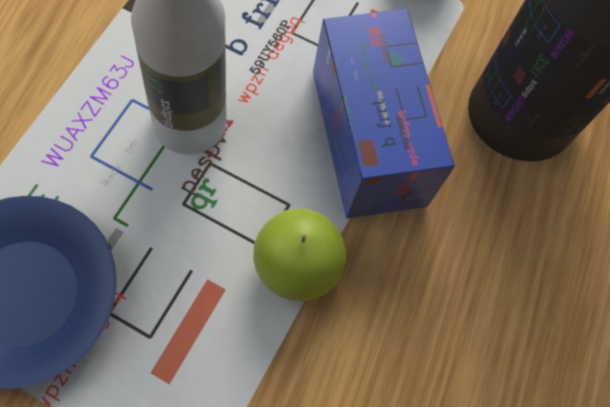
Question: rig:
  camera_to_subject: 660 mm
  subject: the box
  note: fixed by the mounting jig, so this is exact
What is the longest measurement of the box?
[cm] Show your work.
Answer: Distance: about 66.0 cm, as given
Edges: (359, 14), (404, 209)
Apparent span = sqrt((404 - 359)^2 + (209 - 14)^2) = 200 px
Focal length: about 720 px
Real span = distance * apparent span / focal length = 66.0 * 200 / 720 = 18.3 cm
